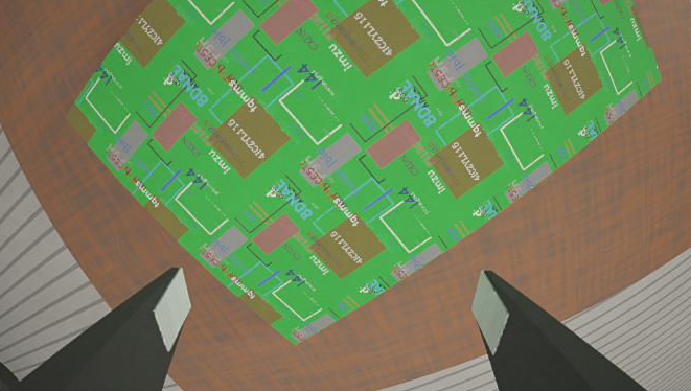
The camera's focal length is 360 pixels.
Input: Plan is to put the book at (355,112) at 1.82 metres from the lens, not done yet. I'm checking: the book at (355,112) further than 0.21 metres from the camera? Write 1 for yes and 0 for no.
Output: 0
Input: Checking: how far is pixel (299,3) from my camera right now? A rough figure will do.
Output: That's 0.12 metres.
